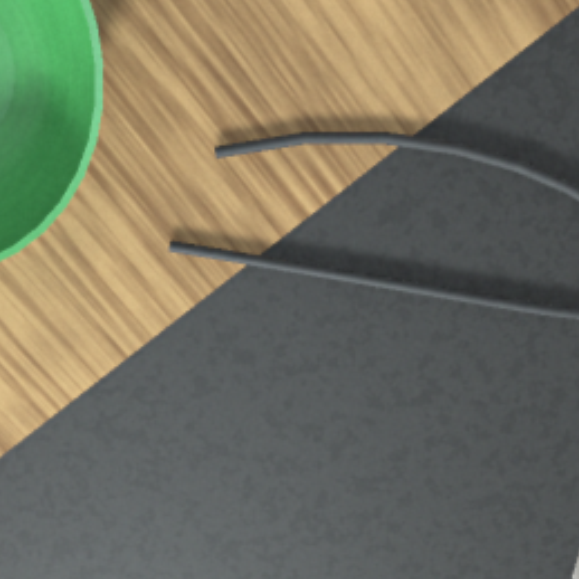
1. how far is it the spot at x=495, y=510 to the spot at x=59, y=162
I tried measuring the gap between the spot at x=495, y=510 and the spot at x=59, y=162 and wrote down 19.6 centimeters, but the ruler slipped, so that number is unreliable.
25.7 centimeters.
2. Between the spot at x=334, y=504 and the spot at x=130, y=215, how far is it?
16.8 centimeters.
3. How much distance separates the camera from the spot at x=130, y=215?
36.7 centimeters.
